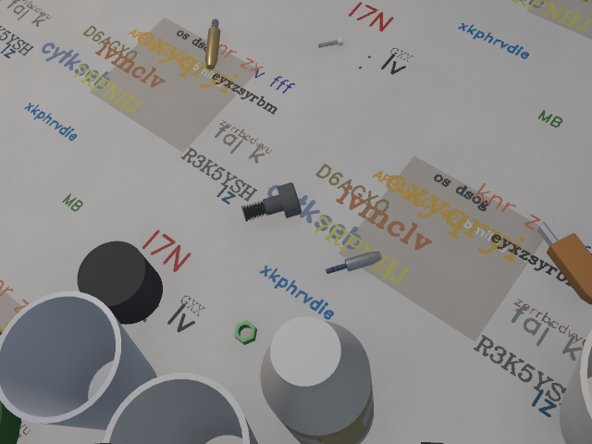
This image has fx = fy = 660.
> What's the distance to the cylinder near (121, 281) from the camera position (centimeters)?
41.5 cm
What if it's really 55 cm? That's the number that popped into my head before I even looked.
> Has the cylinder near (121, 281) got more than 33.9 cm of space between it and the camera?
yes
